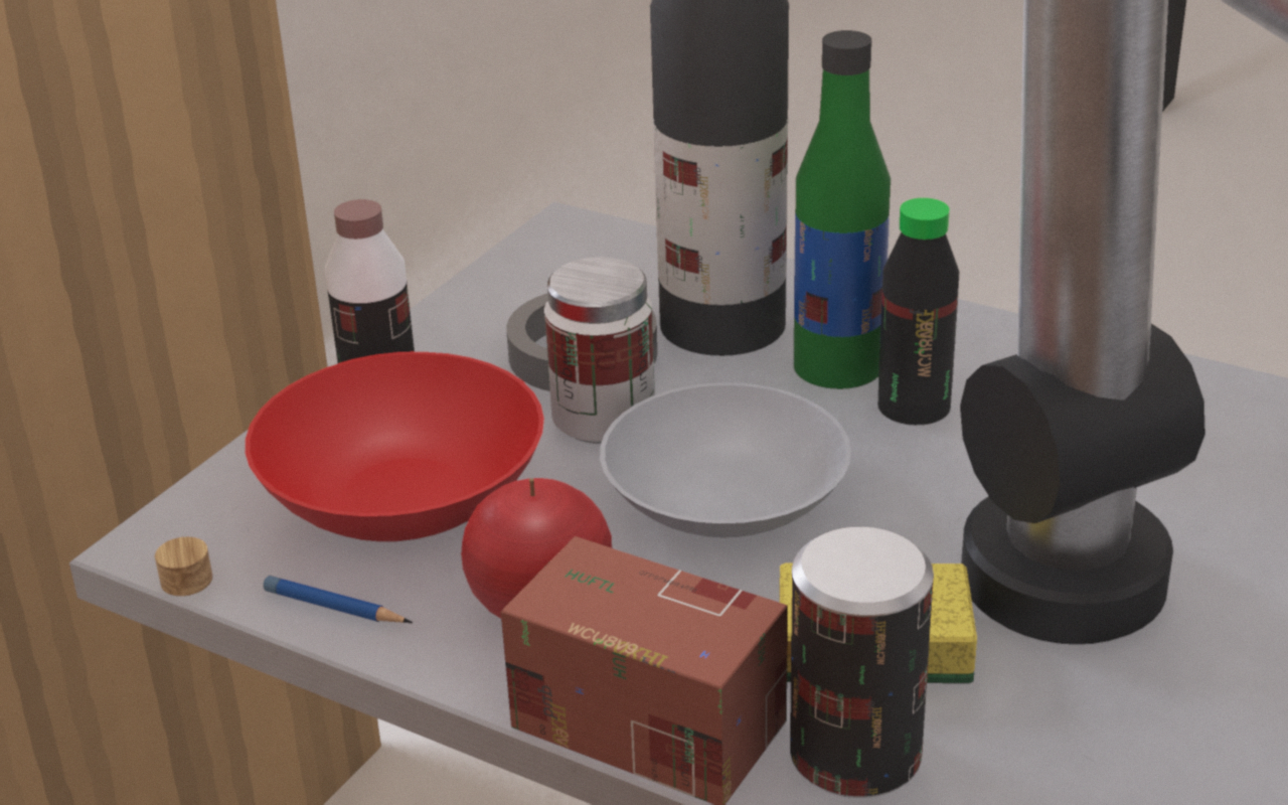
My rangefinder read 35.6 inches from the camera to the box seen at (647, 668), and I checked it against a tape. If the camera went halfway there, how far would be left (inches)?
17.8 inches.

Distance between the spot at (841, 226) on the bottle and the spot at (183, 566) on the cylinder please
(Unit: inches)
~17.6 inches.

